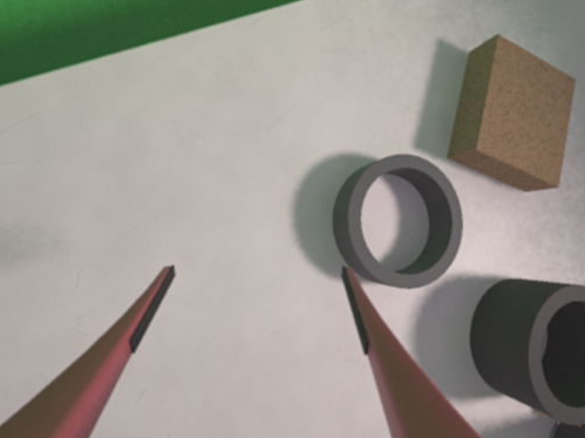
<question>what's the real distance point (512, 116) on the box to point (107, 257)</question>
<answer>roughly 31 cm</answer>
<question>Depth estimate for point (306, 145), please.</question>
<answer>It's roughly 24 cm from the lens.</answer>
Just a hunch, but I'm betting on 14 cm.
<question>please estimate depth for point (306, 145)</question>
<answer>Depth: 24 cm.</answer>
